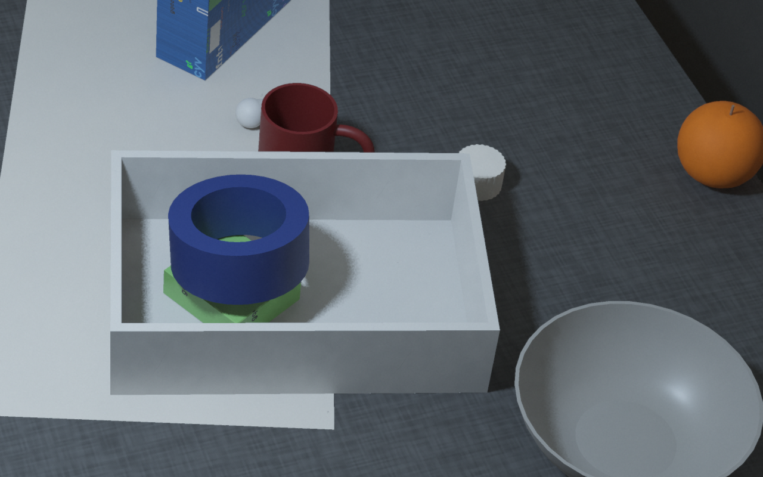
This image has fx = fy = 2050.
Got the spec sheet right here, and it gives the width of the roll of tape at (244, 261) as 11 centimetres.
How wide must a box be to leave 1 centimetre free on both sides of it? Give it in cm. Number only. 13
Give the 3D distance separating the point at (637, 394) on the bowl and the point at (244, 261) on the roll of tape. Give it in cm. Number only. 34
